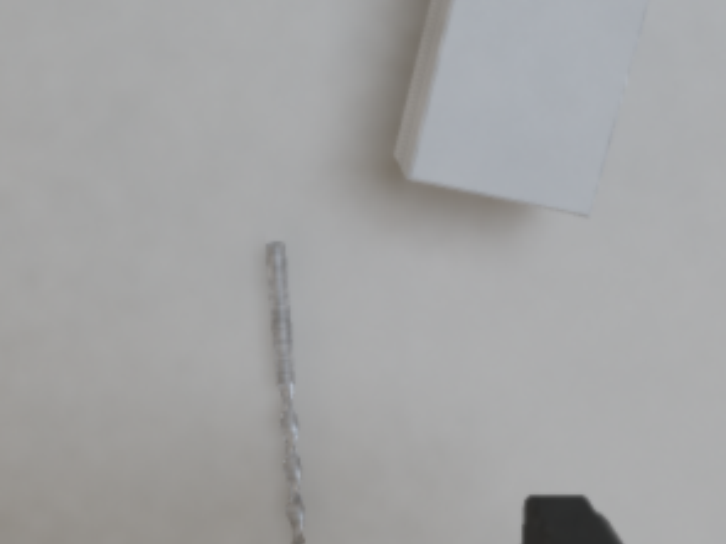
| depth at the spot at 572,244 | 8 inches |
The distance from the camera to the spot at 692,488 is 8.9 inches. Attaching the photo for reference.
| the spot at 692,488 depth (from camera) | 8.9 inches |
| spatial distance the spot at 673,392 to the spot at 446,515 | 1.8 inches |
